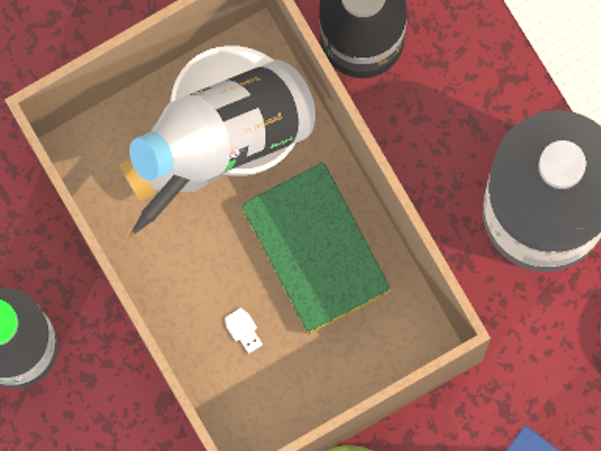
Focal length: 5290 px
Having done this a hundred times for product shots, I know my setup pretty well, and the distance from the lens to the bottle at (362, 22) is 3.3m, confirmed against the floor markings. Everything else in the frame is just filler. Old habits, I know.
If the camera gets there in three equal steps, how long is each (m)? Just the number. 1.1
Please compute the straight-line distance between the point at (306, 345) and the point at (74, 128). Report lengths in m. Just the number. 0.2
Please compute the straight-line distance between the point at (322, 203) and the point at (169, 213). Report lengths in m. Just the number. 0.1
